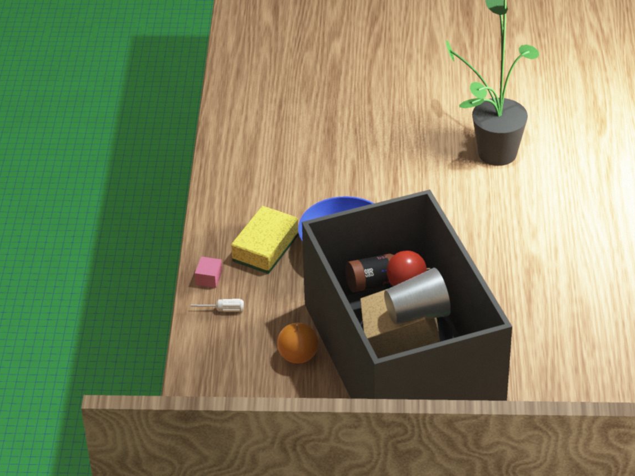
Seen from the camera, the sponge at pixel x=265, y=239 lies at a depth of 2.84 meters.
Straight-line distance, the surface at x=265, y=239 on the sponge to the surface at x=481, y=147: 0.41 meters.
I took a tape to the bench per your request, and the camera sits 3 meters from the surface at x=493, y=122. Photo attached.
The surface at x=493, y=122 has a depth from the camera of 3 meters.
